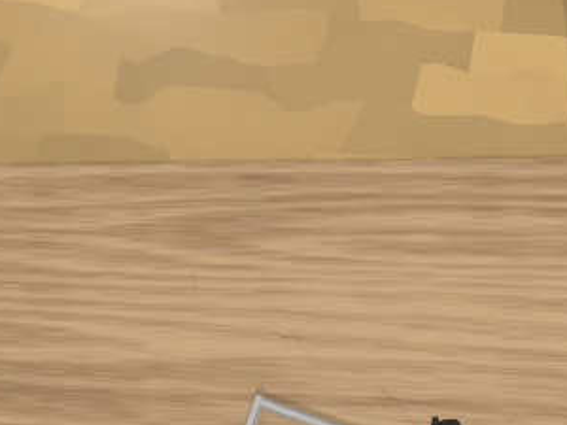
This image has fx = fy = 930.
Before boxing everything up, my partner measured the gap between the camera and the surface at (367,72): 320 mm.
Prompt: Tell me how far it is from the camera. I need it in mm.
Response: 320 mm

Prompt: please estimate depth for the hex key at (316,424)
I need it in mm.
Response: About 294 mm

